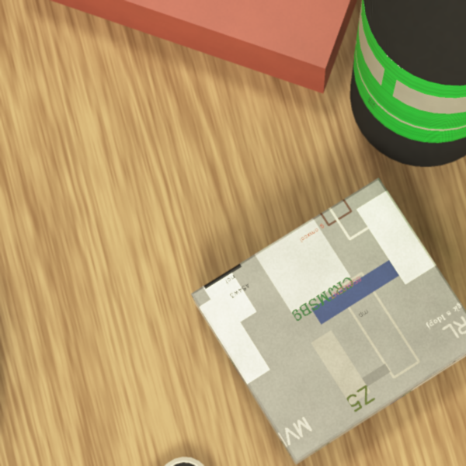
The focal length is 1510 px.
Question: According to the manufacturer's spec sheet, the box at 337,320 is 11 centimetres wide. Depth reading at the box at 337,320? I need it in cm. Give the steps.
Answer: True size = 11.0 cm (your figure)
Opposite edges: (242, 379), (432, 260)
Size in the image = √((432 − 242)² + (379 − 260)²) = 224 px
Depth = focal length × true size ÷ size in the image = 1510 × 11.0 ÷ 224 = 74.2 cm
